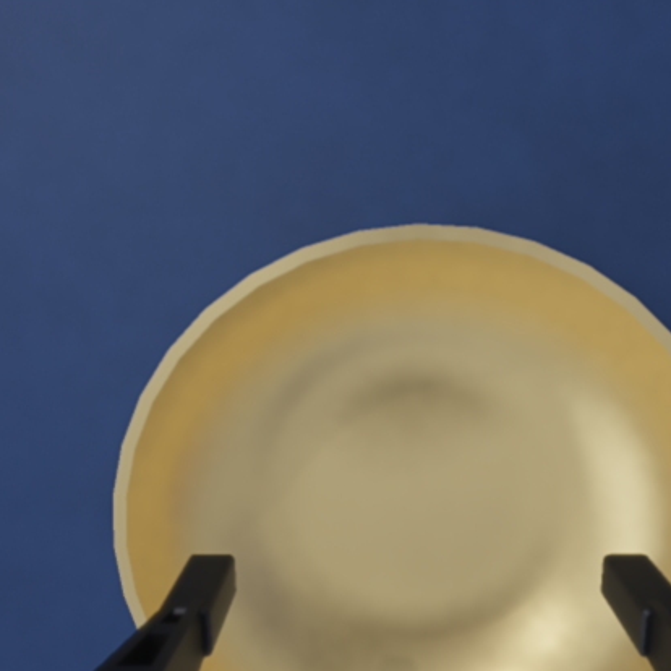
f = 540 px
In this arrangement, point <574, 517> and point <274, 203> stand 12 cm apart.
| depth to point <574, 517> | 15 cm |
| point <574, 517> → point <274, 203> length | 12 cm |
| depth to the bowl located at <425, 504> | 15 cm |
